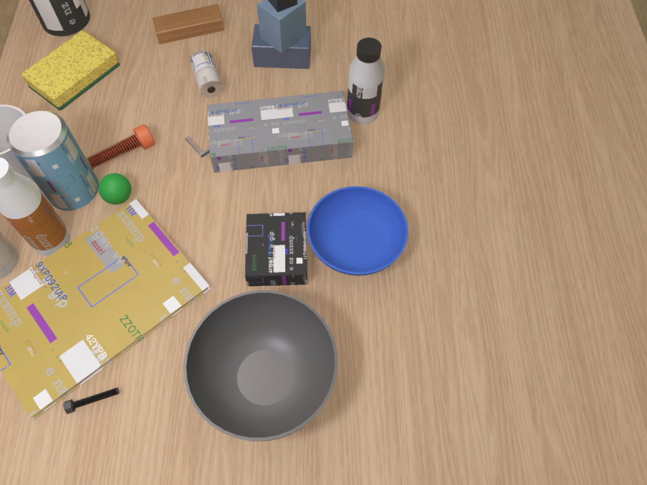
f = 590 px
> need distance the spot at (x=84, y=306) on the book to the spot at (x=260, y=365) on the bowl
8.5in
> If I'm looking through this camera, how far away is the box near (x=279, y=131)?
30.3in
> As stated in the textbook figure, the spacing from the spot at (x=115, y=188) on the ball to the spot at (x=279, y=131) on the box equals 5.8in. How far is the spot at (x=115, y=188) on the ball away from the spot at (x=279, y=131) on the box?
5.8in
